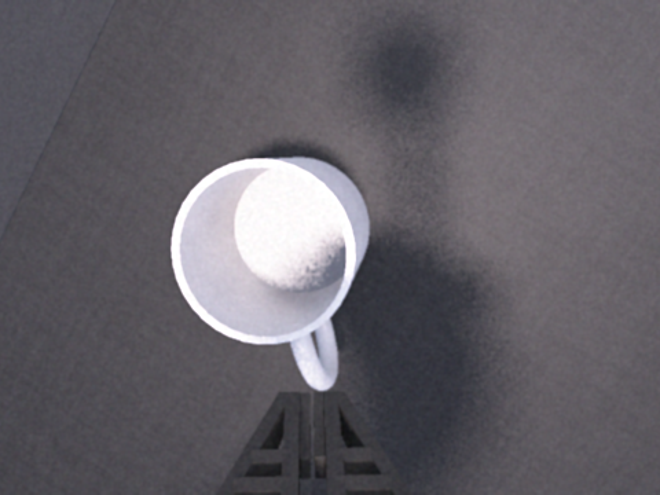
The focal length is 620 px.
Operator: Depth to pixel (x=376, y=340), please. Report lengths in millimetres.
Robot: about 355 millimetres
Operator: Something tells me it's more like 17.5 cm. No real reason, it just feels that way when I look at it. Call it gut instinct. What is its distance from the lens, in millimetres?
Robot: about 355 millimetres
